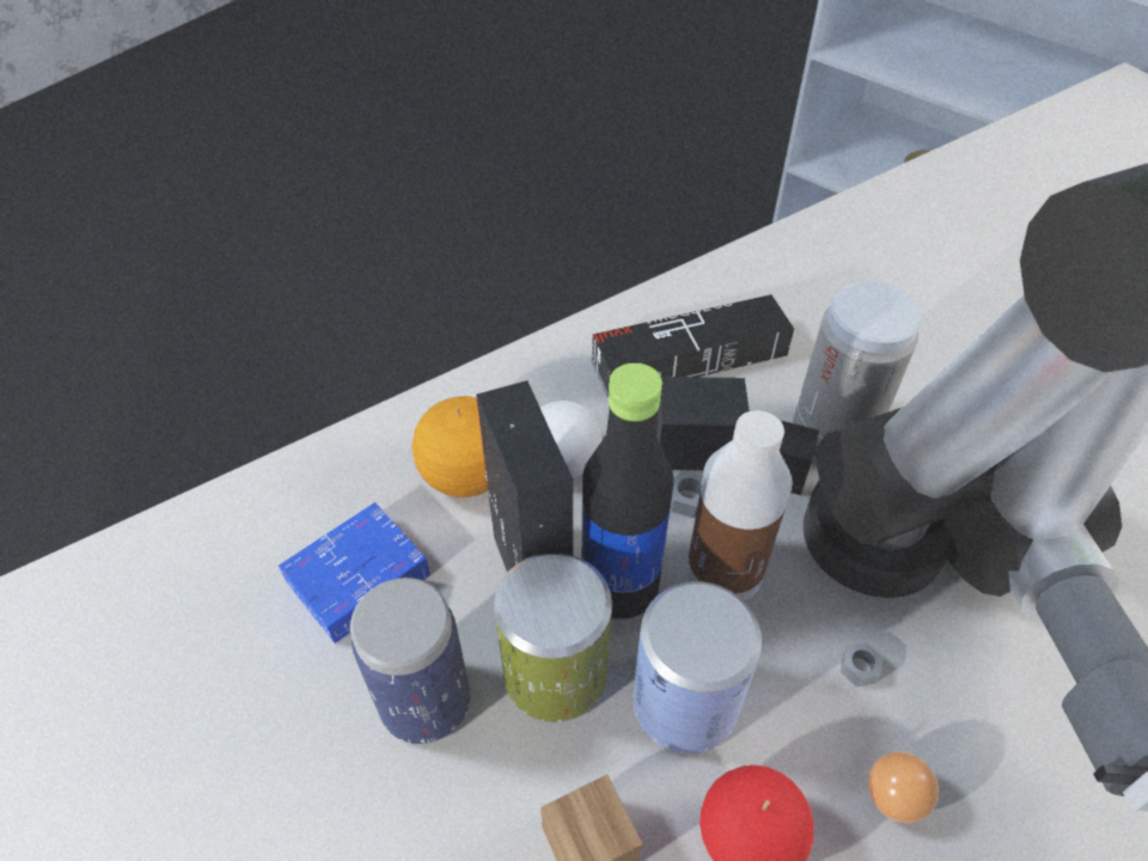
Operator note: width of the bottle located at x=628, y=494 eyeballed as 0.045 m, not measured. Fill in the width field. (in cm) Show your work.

Distance ≈ 58.5 cm
Edge pixels: (582, 490), (672, 492)
Apparent size = √((672 - 582)² + (492 - 490)²) = 90 px
Focal length ≈ 910 px
Physical size = distance · apparent size / focal length = 58.5 · 90 / 910 = 5.8 cm
